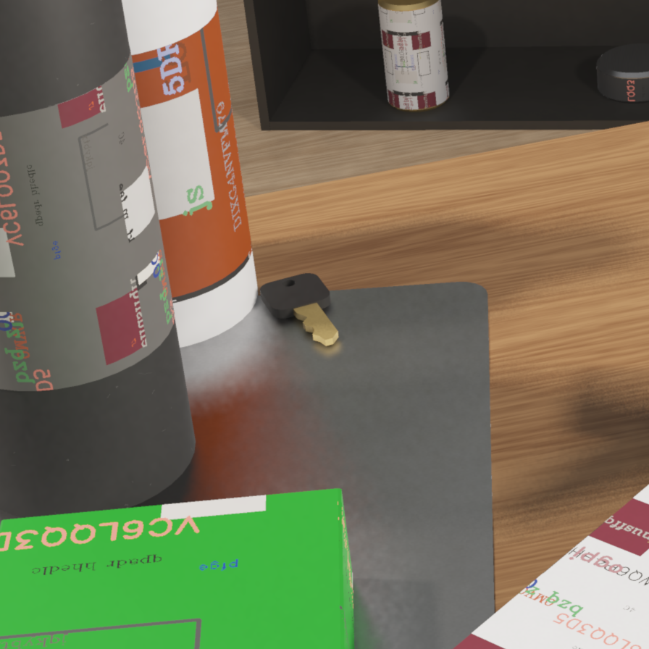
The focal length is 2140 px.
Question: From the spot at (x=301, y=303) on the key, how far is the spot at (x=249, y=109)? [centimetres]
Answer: 174.4 cm

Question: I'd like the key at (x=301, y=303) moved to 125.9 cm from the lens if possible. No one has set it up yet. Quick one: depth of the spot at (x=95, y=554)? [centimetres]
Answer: 49.4 cm

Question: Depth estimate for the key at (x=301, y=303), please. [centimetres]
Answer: 63.5 cm

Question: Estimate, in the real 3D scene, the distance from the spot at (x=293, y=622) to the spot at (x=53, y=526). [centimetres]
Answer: 7.3 cm

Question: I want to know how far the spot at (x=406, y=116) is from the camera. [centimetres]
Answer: 227.4 cm

